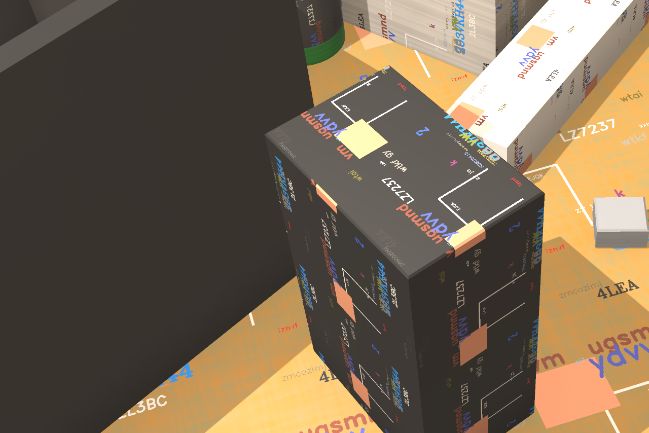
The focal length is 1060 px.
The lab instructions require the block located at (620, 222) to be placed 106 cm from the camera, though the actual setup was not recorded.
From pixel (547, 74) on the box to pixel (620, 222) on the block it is 10.2 cm.
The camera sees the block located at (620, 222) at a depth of 56.7 cm.
